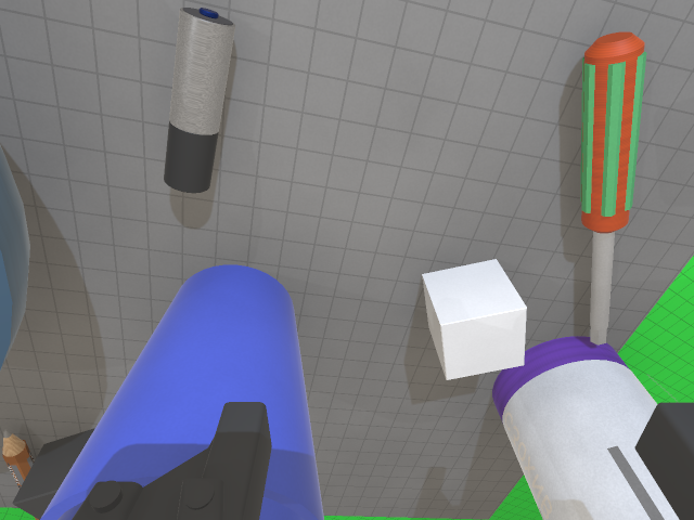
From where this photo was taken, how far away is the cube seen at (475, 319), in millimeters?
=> 155
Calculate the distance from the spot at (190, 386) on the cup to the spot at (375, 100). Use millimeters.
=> 100
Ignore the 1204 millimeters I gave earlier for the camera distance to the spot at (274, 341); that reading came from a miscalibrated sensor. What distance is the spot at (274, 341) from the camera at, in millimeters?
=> 142
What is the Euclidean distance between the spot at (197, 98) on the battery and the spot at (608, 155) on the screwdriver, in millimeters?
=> 126
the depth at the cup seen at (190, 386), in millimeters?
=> 113
